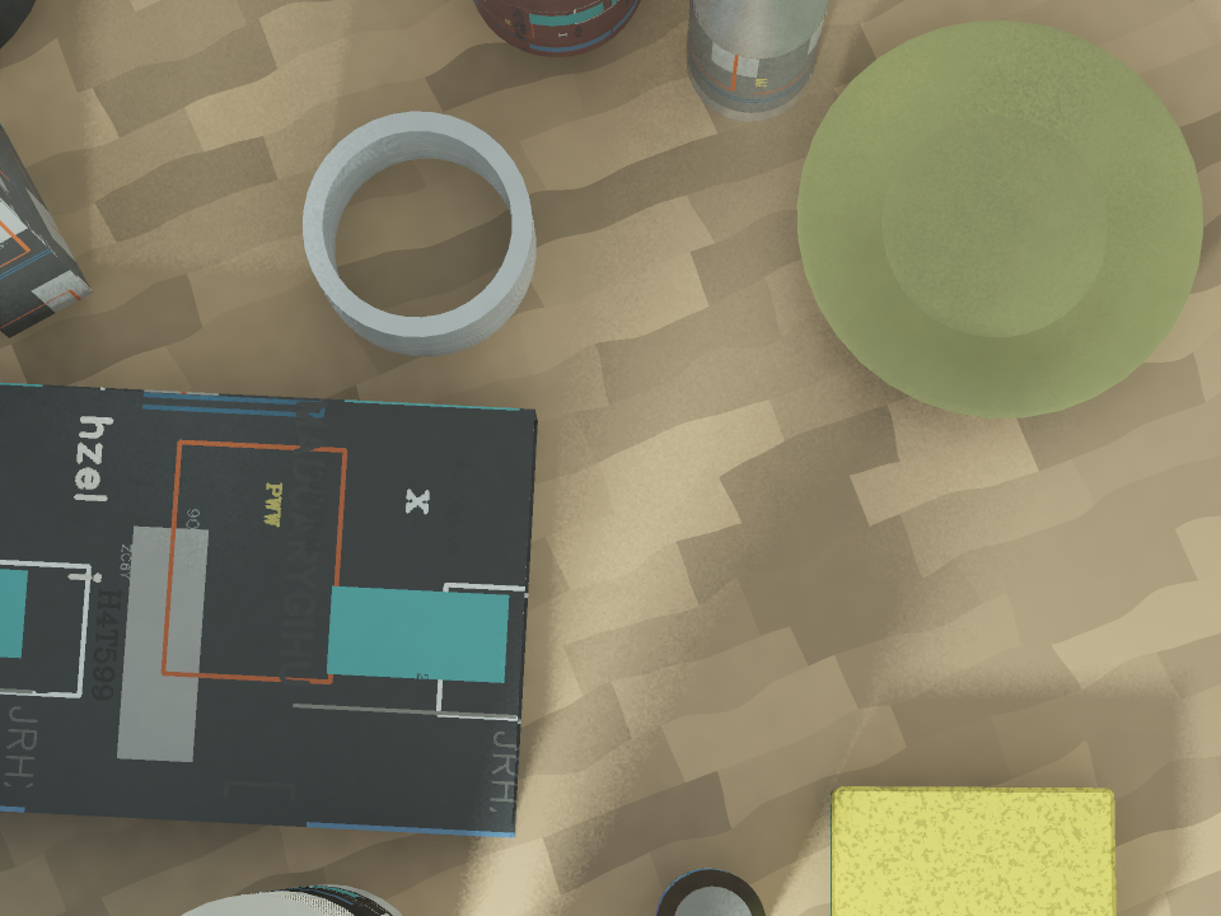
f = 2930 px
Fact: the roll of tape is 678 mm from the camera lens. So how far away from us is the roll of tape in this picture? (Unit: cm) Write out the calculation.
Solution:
Distance from the camera = 67.8 cm (your figure)
No estimate is needed, so the answer is 67.8 cm.
